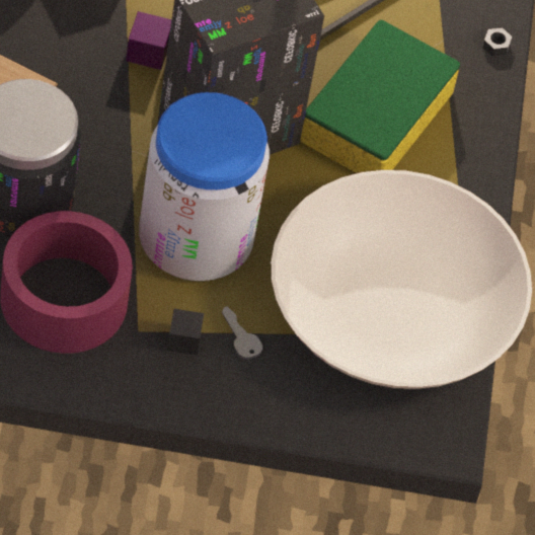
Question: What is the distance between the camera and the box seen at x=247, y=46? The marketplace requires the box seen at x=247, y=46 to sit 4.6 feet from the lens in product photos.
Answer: 8.4 feet

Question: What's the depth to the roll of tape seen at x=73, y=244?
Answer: 8.6 feet

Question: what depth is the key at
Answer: 8.5 feet

